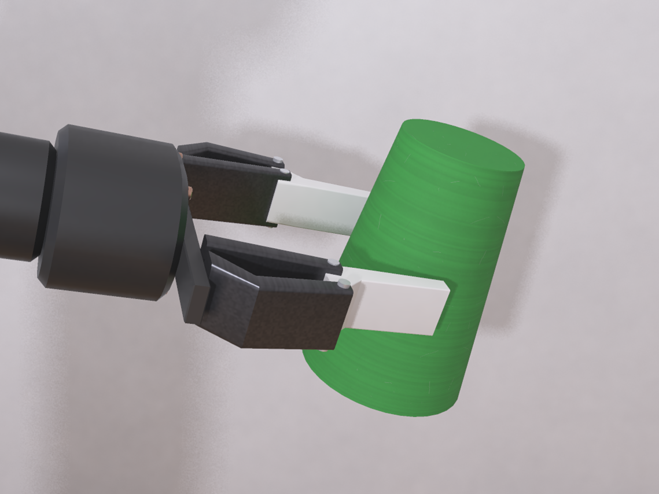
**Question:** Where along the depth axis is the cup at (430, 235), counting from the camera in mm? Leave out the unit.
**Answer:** 341

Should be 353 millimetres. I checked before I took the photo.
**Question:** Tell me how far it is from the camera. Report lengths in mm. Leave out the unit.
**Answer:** 353

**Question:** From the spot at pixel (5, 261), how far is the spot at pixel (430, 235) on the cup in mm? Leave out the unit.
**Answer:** 397

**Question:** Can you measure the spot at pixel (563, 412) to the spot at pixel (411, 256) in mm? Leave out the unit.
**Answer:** 390

